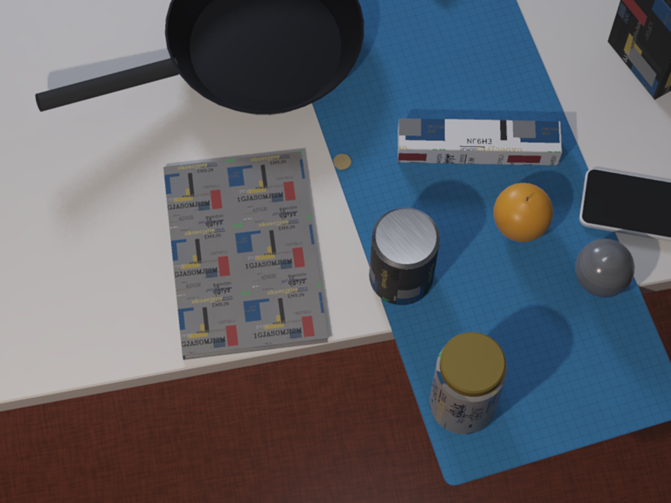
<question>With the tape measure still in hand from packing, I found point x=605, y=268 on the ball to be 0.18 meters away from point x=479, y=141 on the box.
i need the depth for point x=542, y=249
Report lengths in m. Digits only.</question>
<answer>1.52</answer>
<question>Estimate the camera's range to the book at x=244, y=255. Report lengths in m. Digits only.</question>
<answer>1.5</answer>
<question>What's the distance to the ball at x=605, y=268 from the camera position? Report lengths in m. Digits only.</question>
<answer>1.45</answer>
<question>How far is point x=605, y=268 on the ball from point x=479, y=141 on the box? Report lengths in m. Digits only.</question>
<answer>0.18</answer>
